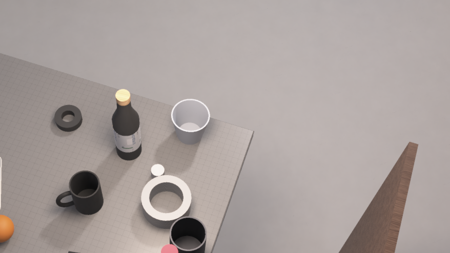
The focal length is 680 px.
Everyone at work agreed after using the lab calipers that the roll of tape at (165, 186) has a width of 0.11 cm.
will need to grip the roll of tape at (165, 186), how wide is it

I think there's been a mix-up: it looks like 0.11 m, not 0.11 cm.

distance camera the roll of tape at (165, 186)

Roughly 1.53 m.

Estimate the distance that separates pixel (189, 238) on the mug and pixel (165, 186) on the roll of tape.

I'd say 0.13 m.

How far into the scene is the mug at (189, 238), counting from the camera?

It's roughly 1.5 m from the lens.

